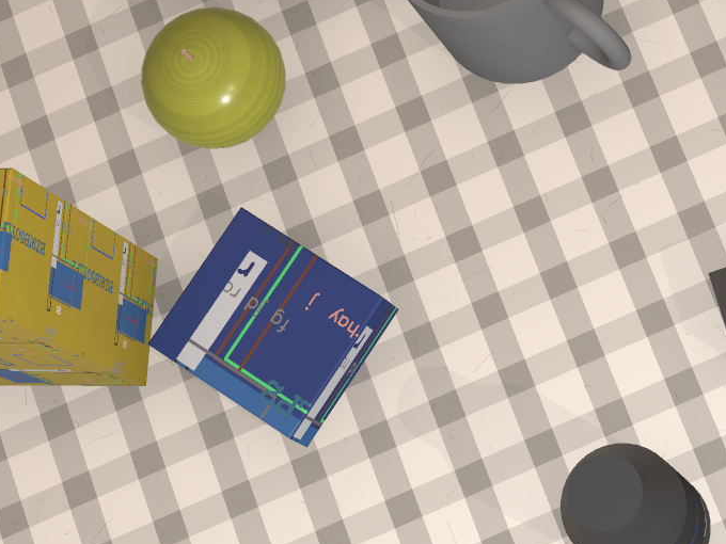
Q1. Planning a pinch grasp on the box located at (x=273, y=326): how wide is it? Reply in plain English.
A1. The width of the box located at (x=273, y=326) is 8.5 centimeters.

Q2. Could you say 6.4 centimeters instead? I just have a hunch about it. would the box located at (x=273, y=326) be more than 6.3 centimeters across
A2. Yes.

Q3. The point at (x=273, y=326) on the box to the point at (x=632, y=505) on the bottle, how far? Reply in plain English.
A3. Taking depth into account, the point at (x=273, y=326) on the box and the point at (x=632, y=505) on the bottle are 22 centimeters apart.

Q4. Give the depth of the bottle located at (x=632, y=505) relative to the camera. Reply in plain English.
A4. Along the camera's viewing axis, the bottle located at (x=632, y=505) is 95.3 centimeters out.

